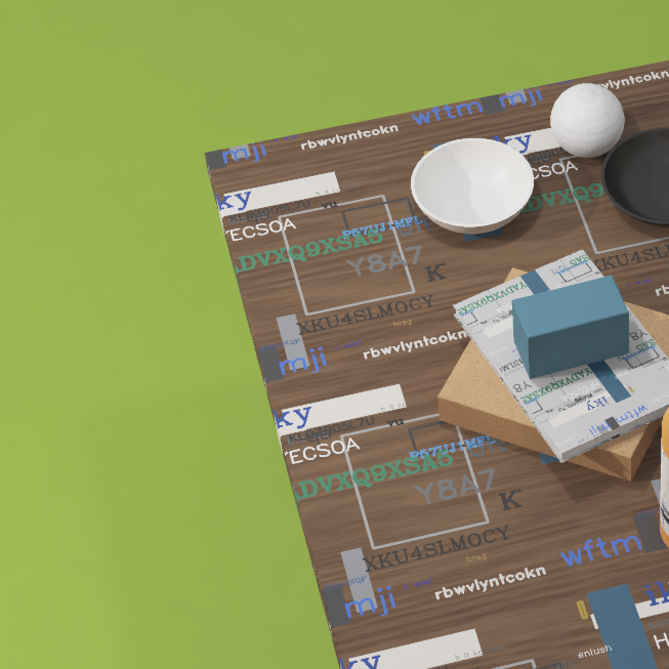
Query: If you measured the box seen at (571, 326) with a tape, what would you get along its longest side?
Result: about 10 centimetres
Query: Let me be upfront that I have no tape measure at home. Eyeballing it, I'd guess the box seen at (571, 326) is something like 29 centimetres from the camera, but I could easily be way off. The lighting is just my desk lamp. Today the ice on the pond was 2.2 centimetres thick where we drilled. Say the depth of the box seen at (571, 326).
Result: about 213 centimetres
